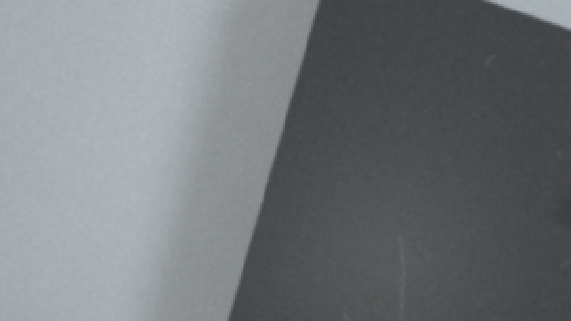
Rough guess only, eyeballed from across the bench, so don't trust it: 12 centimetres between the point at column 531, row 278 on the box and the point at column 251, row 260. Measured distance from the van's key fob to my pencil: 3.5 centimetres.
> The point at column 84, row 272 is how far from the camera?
33.8 centimetres
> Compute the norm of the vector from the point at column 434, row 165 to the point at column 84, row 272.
18.1 centimetres
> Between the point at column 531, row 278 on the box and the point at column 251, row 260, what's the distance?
9.6 centimetres
